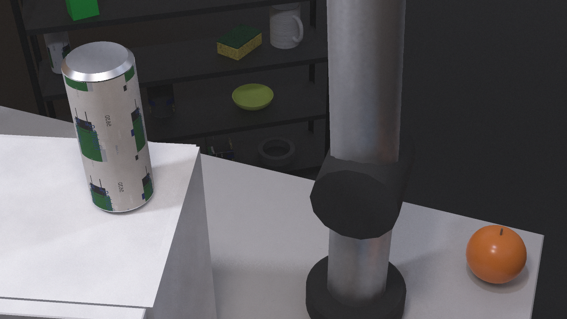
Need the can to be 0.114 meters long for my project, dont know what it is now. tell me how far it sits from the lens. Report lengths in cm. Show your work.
True size ≈ 13.9 cm
Edges: (93, 42), (130, 210)
Size in the image = √((130 - 93)² + (210 - 42)²) = 172 px
Focal length ≈ 750 px
Depth = focal length × true size / size in the image = 750 × 13.9 / 172 = 60.6 cm
